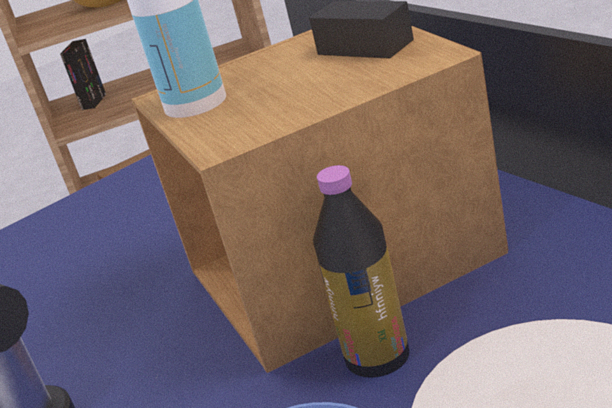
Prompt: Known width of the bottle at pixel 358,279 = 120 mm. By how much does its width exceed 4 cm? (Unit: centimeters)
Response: 8

